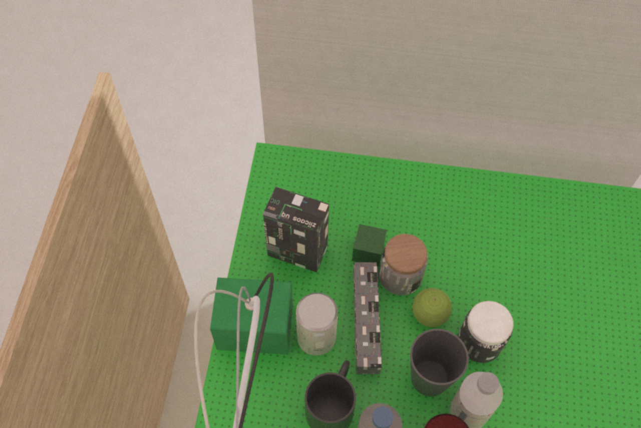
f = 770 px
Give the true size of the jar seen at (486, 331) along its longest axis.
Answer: The true length of the jar seen at (486, 331), not its pixel size, is 11.1 cm.
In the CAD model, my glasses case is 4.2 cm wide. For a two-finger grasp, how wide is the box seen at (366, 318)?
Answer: The width across the box seen at (366, 318) works out to 4.1 cm.
